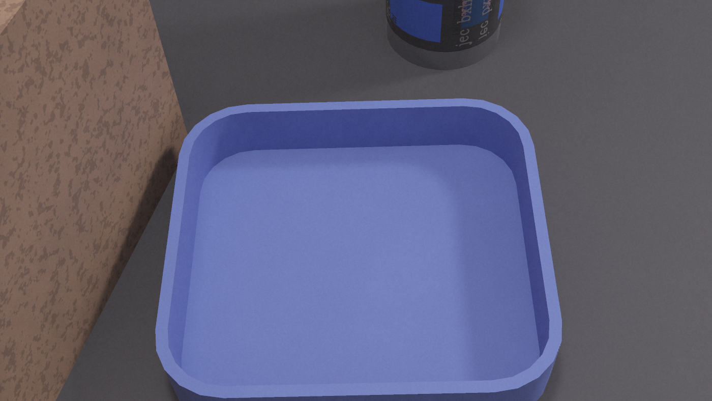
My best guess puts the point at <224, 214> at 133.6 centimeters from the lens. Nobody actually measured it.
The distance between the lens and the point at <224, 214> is 47.4 centimeters.
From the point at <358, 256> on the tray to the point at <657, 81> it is 21 centimeters.
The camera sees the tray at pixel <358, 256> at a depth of 45.7 centimeters.
